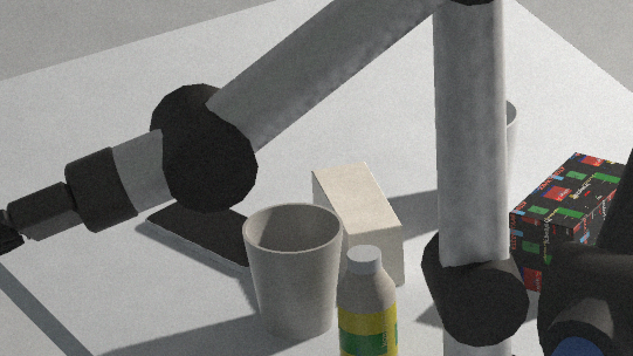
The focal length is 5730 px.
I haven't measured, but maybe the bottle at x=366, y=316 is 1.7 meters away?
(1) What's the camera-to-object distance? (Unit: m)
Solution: about 5 meters
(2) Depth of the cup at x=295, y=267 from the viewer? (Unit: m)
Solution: about 5 meters
